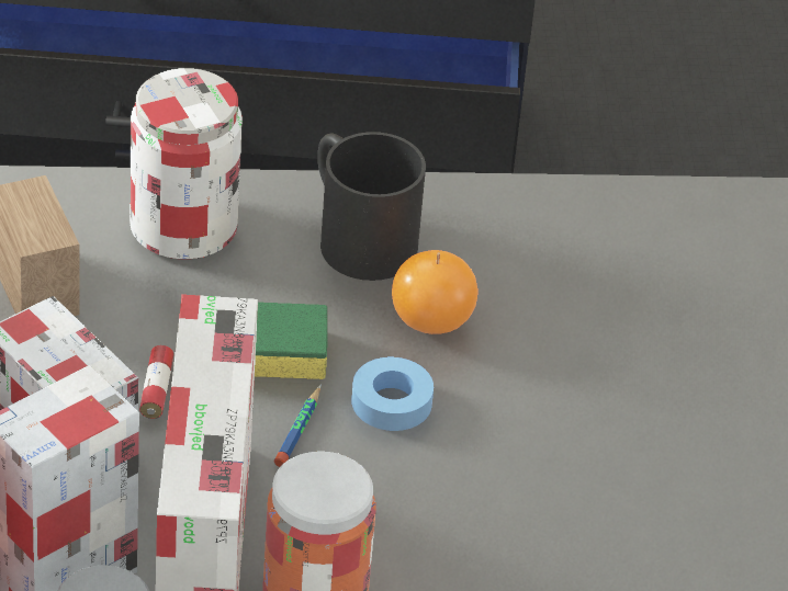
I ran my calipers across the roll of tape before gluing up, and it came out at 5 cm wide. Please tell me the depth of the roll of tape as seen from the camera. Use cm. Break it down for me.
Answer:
Real size = 5.0 cm (as stated)
Opposite edges: (352, 394), (432, 394)
Size in pixels = 432 - 352 = 80 px
Focal length ≈ 3180 px
Distance = focal length × real size / size in pixels = 3180 × 5.0 / 80 = 198.8 cm
